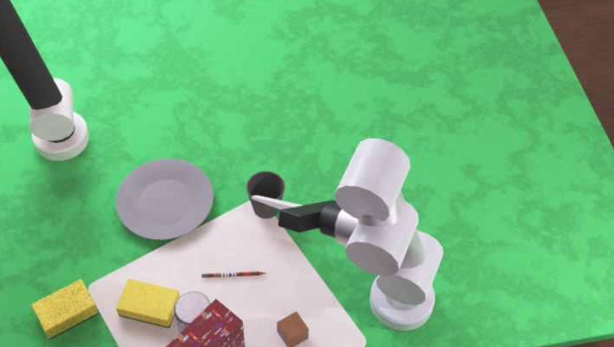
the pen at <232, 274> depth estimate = 5.3 feet.
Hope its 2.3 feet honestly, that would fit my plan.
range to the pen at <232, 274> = 5.3 feet.
